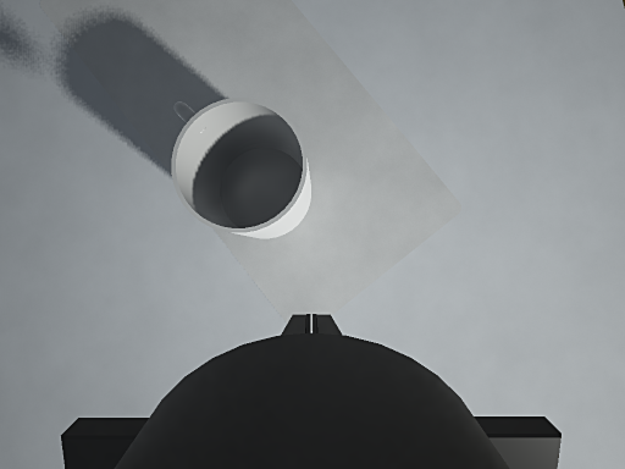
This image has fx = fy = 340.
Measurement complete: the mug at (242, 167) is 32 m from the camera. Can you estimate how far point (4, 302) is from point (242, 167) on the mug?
Approximately 26.8 cm.
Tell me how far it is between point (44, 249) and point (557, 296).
The distance is about 49.6 cm.
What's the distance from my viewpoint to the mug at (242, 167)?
About 32.5 cm, going by the photo. Is 32 m a typo?
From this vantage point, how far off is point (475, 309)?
Roughly 31.7 cm.
